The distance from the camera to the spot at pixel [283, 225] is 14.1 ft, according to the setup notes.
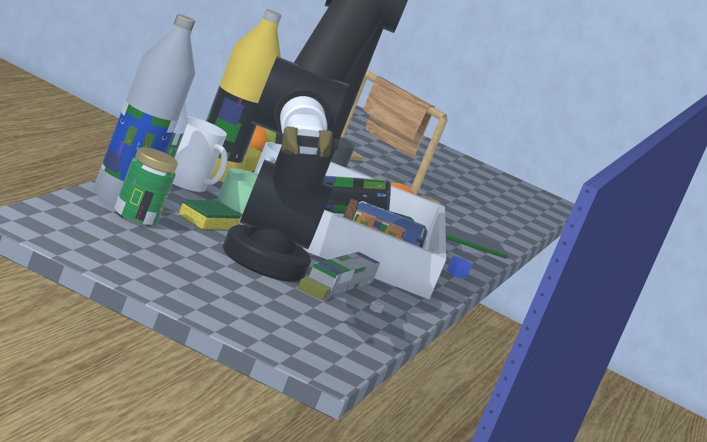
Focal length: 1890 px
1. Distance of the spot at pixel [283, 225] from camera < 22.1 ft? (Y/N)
Y
